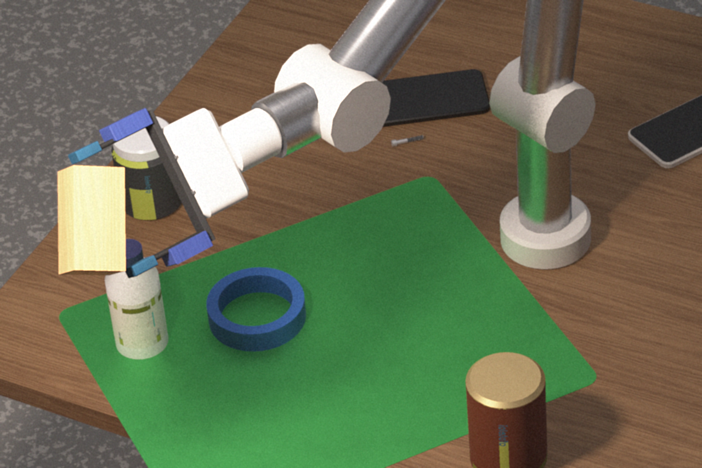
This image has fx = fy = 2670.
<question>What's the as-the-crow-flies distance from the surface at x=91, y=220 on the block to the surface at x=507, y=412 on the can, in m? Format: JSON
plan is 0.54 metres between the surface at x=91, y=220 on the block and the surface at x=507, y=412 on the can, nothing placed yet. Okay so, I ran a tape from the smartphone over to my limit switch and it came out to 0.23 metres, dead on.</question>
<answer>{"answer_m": 0.45}</answer>
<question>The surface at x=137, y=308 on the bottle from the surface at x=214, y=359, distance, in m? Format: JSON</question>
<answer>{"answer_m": 0.1}</answer>
